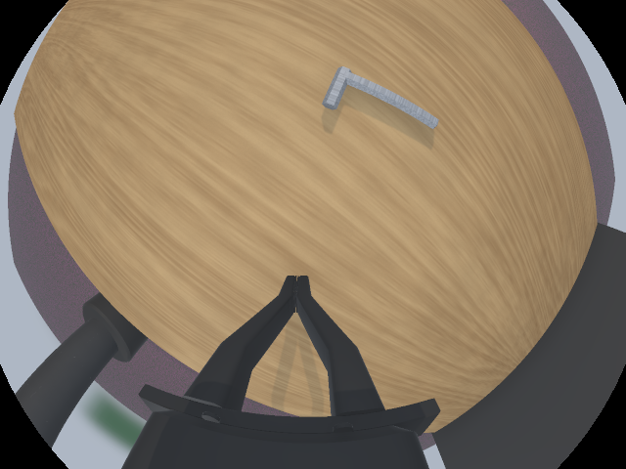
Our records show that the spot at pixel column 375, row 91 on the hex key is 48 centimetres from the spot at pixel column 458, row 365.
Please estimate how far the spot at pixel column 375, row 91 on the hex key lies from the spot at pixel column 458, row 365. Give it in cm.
48cm
